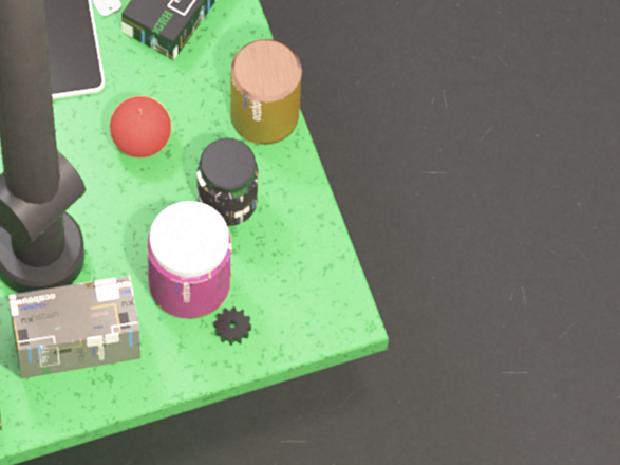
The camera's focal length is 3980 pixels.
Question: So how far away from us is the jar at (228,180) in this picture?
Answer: The camera sees the jar at (228,180) at a depth of 4.11m.

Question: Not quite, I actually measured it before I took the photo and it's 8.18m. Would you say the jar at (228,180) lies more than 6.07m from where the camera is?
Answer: yes

